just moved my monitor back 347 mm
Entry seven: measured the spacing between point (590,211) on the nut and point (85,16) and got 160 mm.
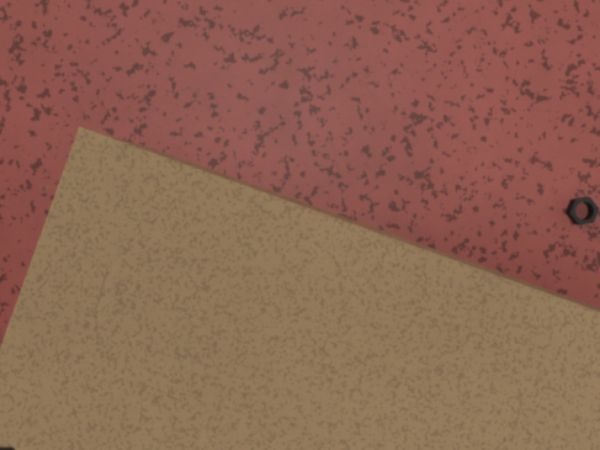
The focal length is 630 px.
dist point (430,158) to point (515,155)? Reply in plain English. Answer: The straight-line distance between point (430,158) and point (515,155) is 26 mm.
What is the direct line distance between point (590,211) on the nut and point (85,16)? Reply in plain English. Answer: From point (590,211) on the nut to point (85,16) it is 160 mm.
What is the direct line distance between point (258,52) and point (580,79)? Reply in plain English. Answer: The distance from point (258,52) to point (580,79) is 97 mm.
